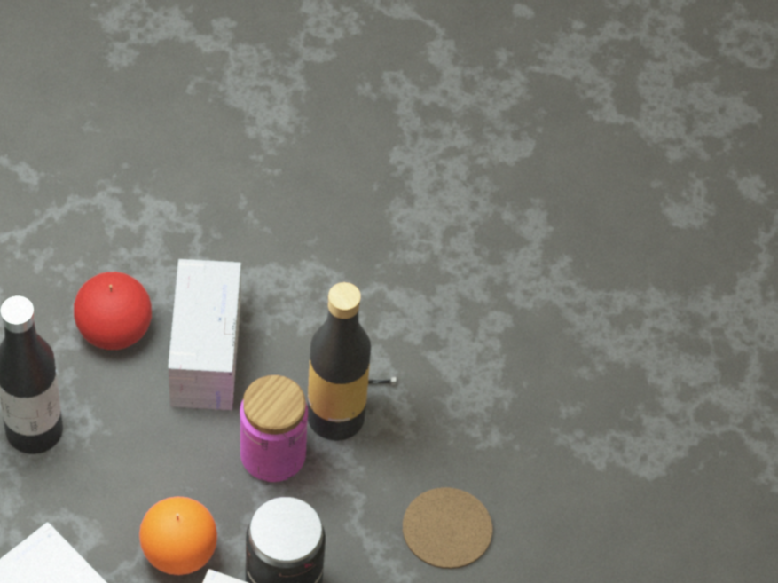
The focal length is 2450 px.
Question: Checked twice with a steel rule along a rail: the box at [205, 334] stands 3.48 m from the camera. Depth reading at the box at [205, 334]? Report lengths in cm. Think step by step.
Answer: Distance = 348.0 cm, as given
Answer: 348.0 cm
